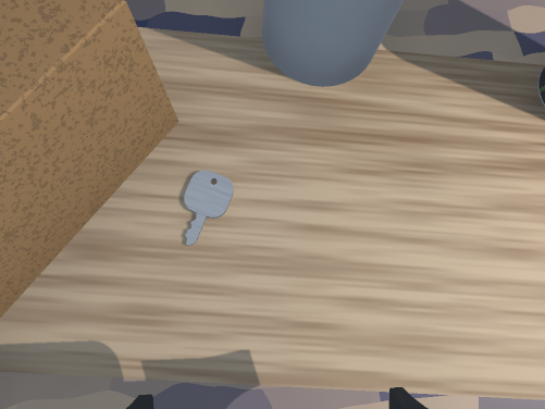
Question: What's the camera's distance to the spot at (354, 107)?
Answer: About 23.5 cm.

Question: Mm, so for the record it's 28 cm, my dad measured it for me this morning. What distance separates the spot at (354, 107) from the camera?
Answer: 28 cm.

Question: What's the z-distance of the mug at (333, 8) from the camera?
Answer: About 20.3 cm.

